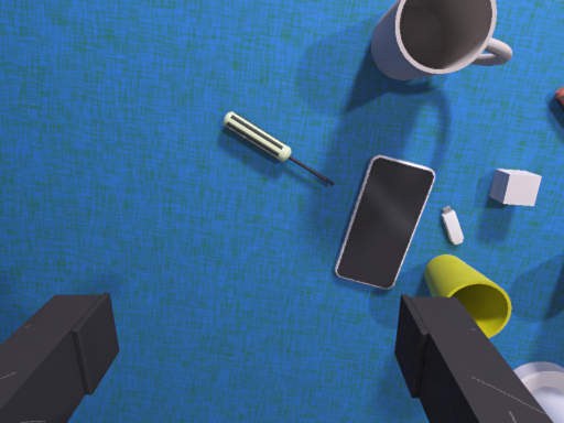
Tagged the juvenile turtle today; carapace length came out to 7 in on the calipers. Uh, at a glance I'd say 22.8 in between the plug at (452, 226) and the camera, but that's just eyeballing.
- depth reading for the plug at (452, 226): 16.7 in
